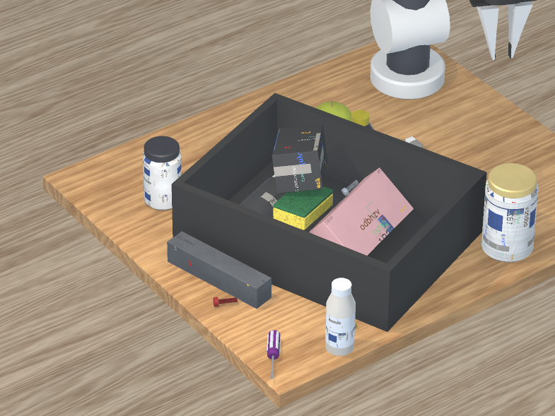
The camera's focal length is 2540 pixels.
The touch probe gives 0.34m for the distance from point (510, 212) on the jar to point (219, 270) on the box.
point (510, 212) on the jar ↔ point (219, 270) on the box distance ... 0.34m.
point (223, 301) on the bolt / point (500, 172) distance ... 0.35m.
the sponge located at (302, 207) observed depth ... 2.92m.
